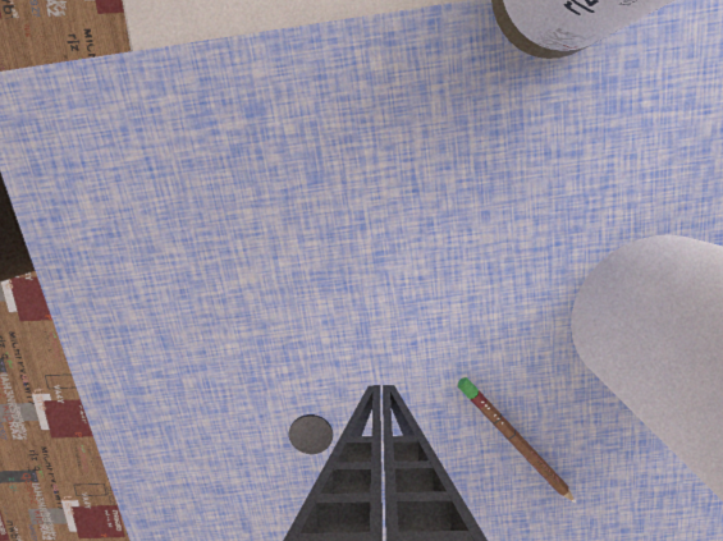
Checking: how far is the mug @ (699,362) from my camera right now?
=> ~5.2in
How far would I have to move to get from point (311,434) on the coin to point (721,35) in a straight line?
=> ~11.1in
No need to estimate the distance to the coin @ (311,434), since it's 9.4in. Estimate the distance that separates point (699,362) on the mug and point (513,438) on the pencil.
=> ~4.6in
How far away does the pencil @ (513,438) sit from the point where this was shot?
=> ~9in
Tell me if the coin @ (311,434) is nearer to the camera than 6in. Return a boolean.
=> False
